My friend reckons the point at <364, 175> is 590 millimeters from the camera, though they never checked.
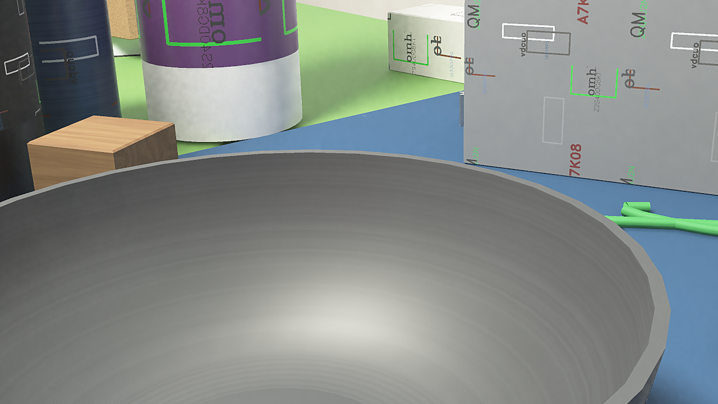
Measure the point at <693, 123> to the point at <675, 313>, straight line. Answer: 120 millimeters
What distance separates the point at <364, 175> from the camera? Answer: 280 millimeters
